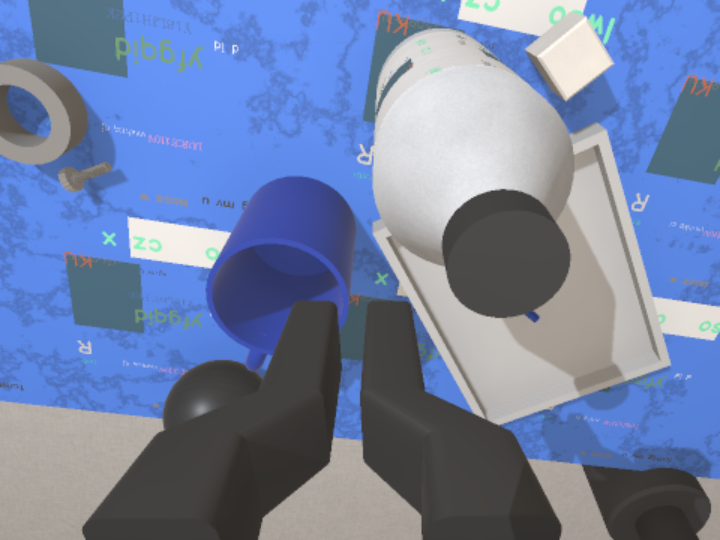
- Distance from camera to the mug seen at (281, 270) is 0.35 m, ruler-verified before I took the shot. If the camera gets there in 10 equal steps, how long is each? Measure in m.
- 0.035 m
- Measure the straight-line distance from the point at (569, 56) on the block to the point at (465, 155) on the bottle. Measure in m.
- roughly 0.15 m
